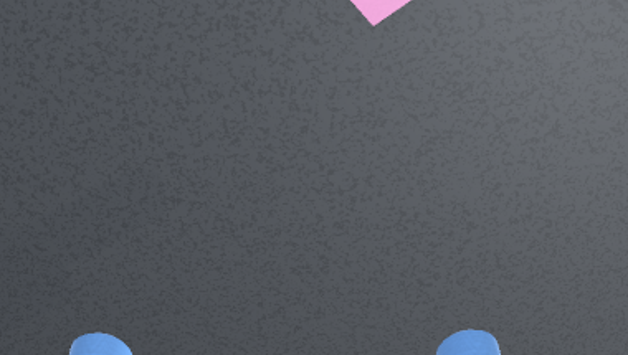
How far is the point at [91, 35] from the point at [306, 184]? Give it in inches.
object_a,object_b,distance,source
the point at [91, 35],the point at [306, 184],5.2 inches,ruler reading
5.2 inches.

